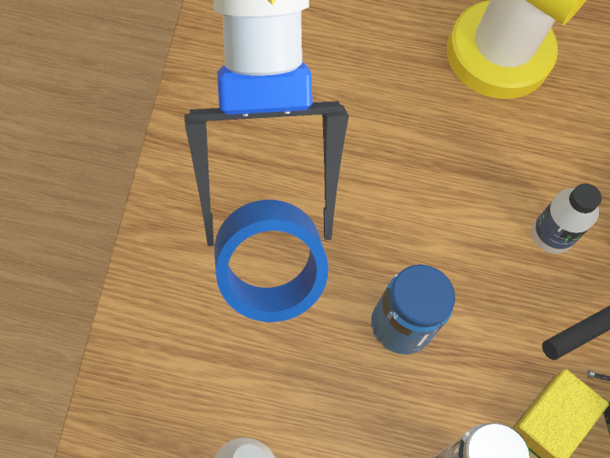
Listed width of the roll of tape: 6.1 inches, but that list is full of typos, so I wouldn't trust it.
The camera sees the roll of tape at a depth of 35.2 inches.
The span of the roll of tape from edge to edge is 3.7 inches.
